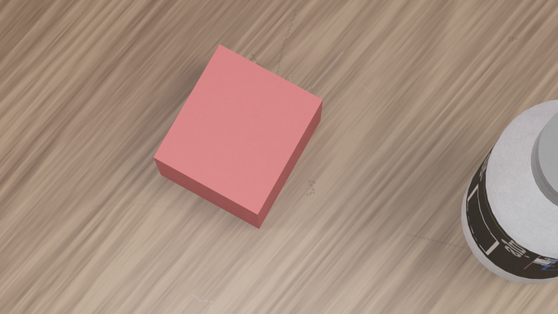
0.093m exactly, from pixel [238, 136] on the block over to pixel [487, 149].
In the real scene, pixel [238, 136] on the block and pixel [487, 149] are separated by 0.093m, point to point.
